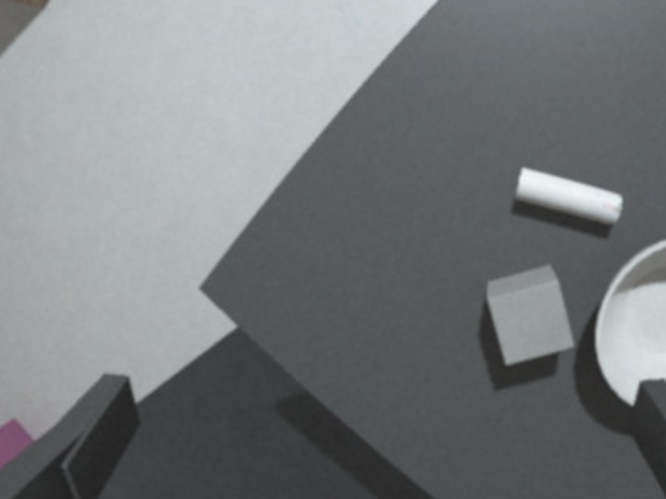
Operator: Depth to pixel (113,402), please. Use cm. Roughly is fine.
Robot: 10 cm
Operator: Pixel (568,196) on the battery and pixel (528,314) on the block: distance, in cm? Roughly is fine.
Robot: 8 cm
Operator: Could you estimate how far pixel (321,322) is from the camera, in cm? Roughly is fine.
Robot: 42 cm
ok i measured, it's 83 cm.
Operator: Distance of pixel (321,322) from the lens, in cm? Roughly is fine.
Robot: 83 cm
